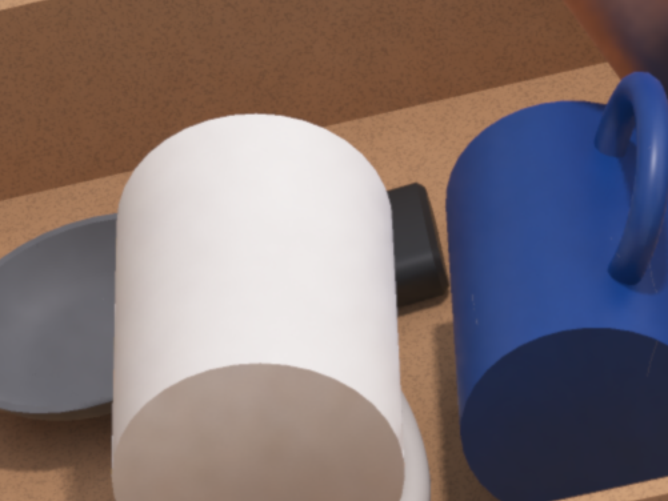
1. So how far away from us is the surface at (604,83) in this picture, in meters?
1.55 m
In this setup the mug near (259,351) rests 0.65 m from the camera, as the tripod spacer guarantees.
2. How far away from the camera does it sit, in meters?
0.65 m
